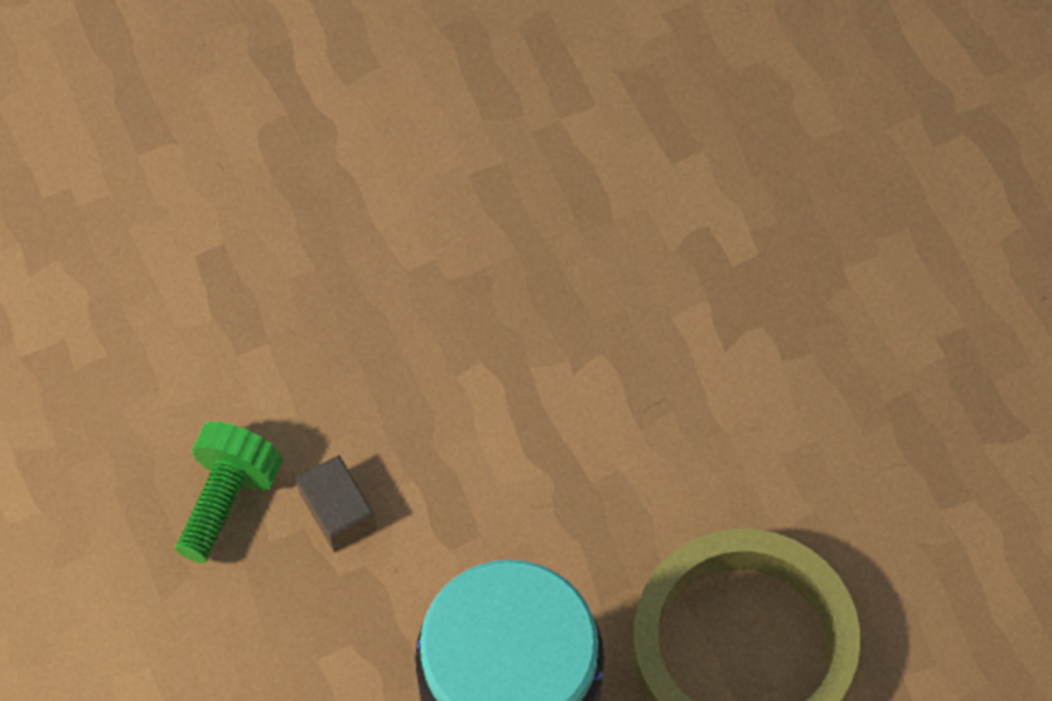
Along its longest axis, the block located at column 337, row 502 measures 36 millimeters.
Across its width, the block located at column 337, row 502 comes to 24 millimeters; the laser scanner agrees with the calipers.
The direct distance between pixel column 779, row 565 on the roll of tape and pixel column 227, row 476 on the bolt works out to 262 millimeters.
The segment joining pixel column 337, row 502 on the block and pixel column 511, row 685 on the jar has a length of 186 millimeters.
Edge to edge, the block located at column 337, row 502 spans 24 millimeters.
